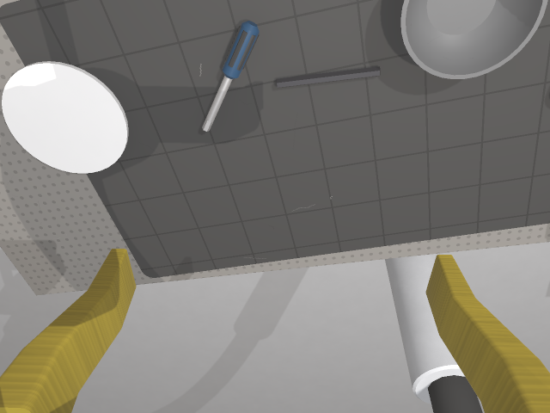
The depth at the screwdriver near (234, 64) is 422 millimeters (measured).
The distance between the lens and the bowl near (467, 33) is 410 millimeters.
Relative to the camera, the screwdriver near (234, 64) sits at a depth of 422 millimeters.
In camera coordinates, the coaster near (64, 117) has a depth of 475 millimeters.
